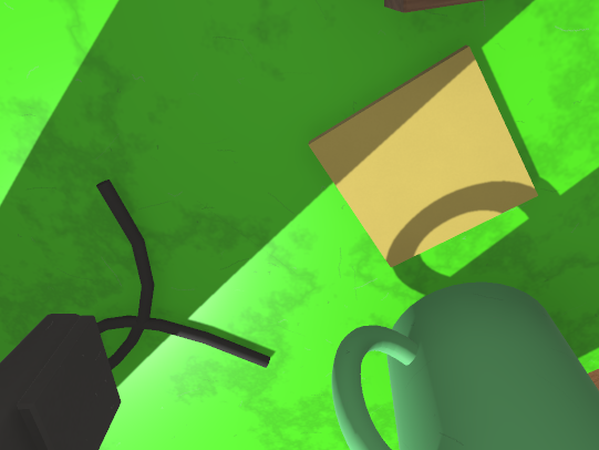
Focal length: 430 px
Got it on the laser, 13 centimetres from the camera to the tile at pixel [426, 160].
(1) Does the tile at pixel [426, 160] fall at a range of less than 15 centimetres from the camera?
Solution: Yes.
